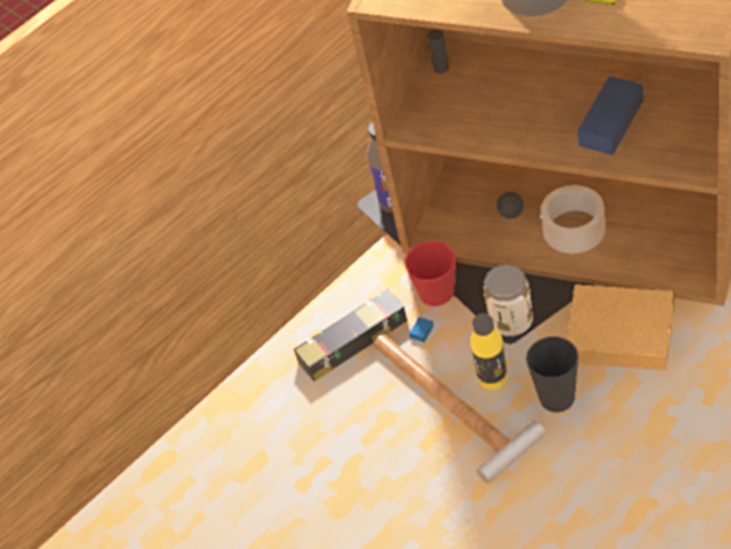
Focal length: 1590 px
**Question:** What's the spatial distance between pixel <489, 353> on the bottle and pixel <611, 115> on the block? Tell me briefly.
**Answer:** Looks like 1.2 ft.

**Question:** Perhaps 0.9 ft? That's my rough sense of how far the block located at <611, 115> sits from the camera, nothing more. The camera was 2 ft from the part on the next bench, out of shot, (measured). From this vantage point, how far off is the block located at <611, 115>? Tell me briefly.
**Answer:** Depth: 7.3 ft.

